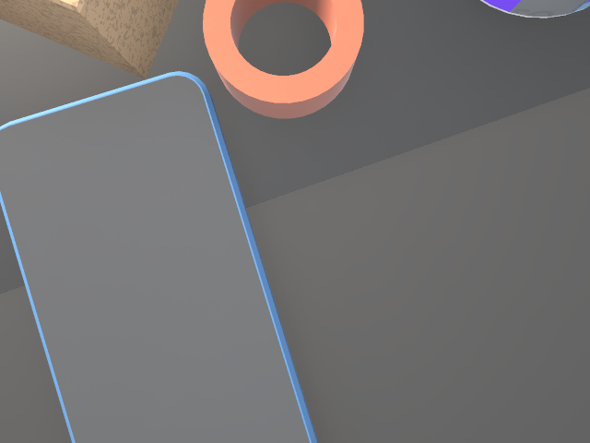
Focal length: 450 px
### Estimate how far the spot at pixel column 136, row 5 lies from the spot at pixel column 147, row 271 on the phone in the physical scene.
8 centimetres

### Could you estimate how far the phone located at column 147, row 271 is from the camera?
14.5 centimetres

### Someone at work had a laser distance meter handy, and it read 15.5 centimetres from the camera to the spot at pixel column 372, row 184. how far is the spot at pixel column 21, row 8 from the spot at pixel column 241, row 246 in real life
9.2 centimetres

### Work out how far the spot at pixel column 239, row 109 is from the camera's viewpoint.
15.5 centimetres

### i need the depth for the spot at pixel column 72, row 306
14.5 centimetres

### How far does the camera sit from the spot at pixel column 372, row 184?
15.5 centimetres

